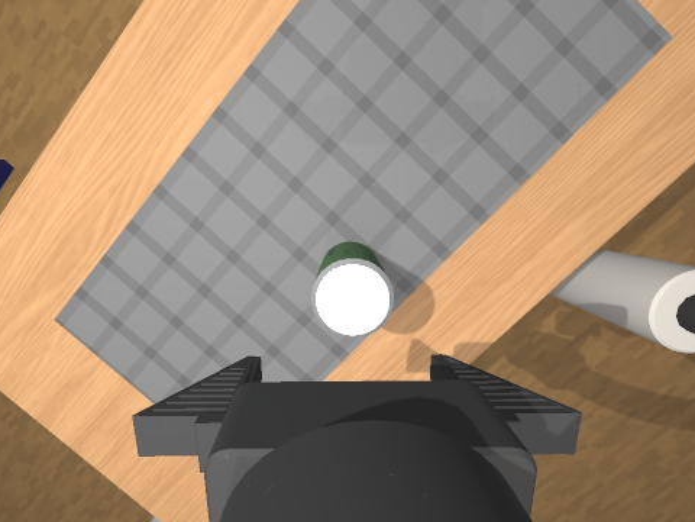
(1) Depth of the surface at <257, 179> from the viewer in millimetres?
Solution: 370
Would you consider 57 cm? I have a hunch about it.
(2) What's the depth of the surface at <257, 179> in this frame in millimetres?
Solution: 370
